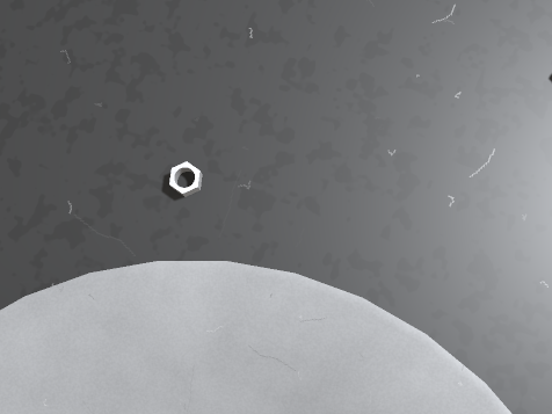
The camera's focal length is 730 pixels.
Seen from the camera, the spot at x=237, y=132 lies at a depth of 9.8 inches.
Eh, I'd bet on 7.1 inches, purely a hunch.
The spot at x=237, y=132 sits 9.8 inches from the camera.
